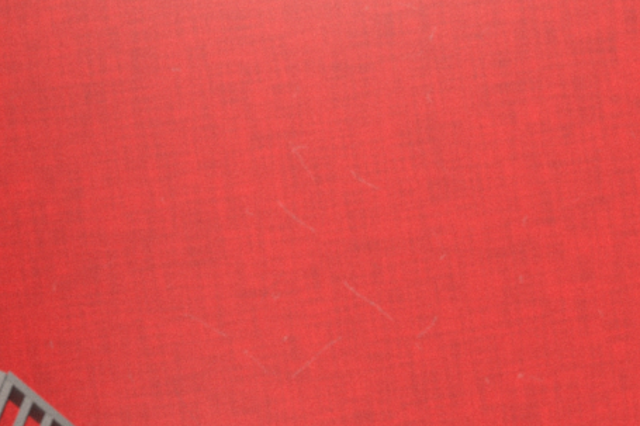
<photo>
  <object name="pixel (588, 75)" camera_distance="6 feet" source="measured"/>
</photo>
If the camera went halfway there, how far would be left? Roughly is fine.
3 feet
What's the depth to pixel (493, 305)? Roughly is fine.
6 feet
